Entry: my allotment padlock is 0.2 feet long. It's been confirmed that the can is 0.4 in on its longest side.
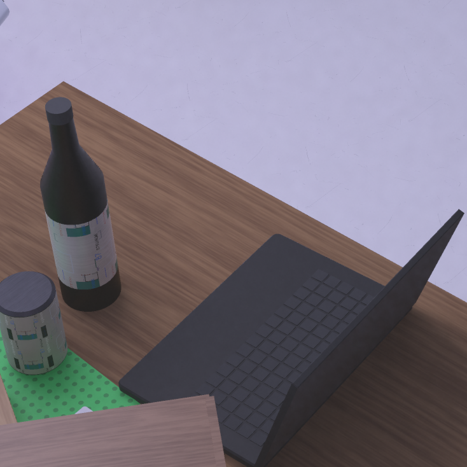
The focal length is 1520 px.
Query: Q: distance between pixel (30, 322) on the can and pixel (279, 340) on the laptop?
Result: 1 foot
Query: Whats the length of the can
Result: Roughly 0.4 feet. The 0.4 in figure must have the wrong number or unit.
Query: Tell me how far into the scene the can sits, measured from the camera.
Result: 5.8 feet
